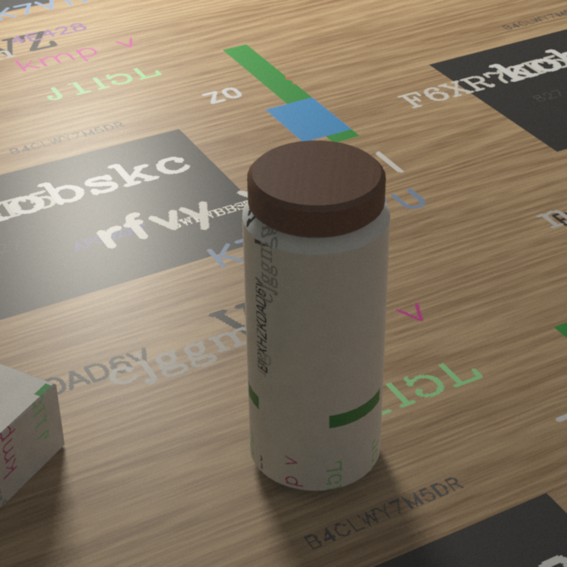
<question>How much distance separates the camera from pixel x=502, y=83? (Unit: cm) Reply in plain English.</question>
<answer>92.5 cm from the camera.</answer>
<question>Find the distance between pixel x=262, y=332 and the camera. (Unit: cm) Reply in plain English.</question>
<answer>It's 54.2 cm away.</answer>
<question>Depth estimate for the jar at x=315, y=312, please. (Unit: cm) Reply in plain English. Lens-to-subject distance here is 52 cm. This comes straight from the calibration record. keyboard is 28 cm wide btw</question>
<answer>It's 52 cm, as stated.</answer>
